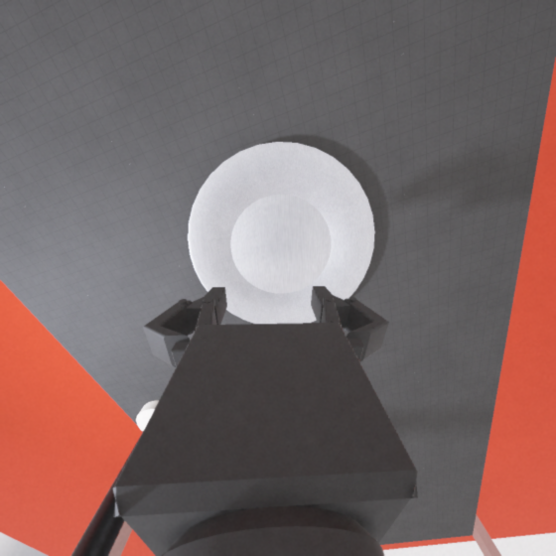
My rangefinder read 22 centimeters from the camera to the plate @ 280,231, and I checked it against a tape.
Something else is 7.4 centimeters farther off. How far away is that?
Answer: Going by the figure you gave, it's 29.4 centimeters.
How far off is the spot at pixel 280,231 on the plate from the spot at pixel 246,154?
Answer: A string stretched from the spot at pixel 280,231 on the plate to the spot at pixel 246,154 would measure 8.2 centimeters.
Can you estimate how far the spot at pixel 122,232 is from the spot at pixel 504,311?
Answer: The vector from the spot at pixel 504,311 to the spot at pixel 122,232 has a length of 50.7 centimeters.
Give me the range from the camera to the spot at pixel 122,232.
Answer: The camera is separated from the spot at pixel 122,232 by 22.5 centimeters.
